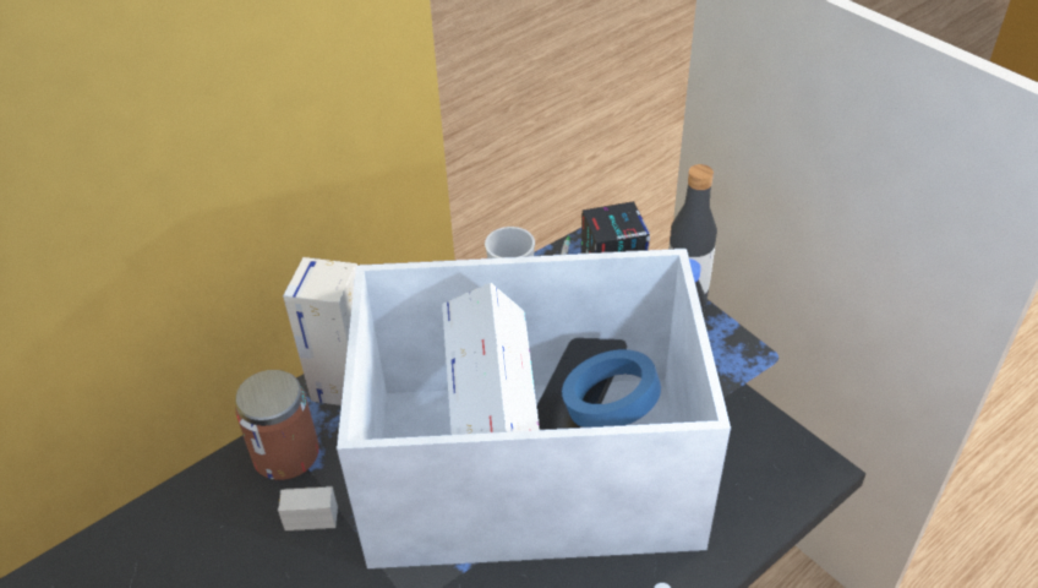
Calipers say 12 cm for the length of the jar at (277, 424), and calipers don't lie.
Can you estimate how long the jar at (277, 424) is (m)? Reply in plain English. 0.12 m end to end.
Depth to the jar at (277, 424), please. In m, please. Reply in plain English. It's 1.045 m away.
